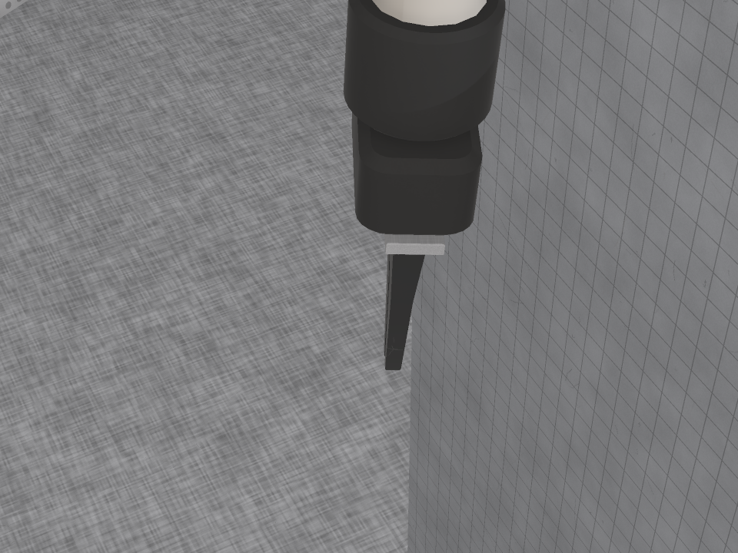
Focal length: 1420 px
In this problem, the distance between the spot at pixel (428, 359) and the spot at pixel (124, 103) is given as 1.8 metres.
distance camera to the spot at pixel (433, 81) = 0.623 metres.
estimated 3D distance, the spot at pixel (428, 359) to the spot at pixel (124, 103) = 1.8 metres.
